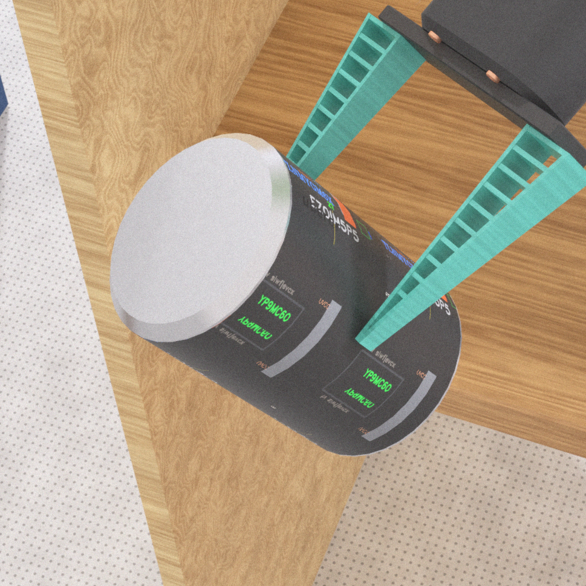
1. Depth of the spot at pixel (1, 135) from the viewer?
204.6 cm
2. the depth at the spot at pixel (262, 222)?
45.8 cm
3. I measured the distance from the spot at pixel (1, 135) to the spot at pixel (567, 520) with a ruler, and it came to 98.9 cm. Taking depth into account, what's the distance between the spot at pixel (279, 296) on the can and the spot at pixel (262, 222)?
2.5 cm
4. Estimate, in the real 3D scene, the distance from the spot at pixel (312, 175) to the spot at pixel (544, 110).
10.3 cm
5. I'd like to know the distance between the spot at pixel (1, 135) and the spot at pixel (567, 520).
98.9 cm
